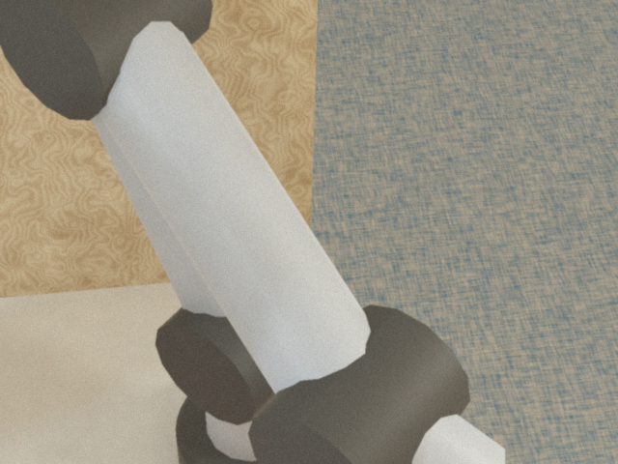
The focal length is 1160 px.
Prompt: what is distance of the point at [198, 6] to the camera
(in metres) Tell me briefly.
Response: Measured from the camera, the point at [198, 6] is 0.623 m away.

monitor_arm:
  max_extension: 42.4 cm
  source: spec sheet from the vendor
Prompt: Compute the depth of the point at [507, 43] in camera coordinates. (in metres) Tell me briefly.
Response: The range from the camera to the point at [507, 43] is 2.47 m.

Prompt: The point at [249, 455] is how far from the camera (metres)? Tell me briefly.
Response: The point at [249, 455] sits 0.777 m from the camera.

